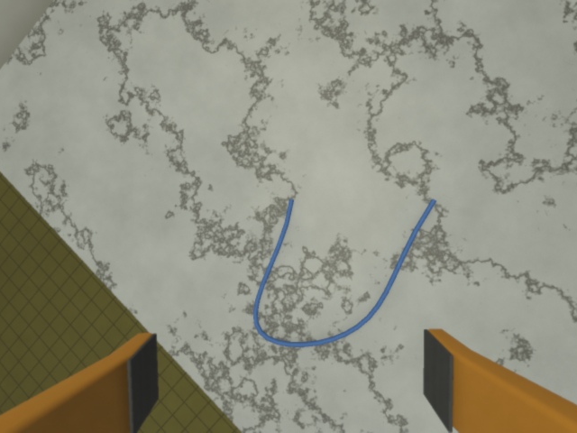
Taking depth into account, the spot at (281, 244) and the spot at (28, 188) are 306 millimeters apart.
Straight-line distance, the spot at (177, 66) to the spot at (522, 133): 353 millimeters.
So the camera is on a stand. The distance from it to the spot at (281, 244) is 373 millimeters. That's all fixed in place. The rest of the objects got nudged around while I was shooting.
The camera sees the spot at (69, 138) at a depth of 430 millimeters.
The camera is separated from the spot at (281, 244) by 373 millimeters.
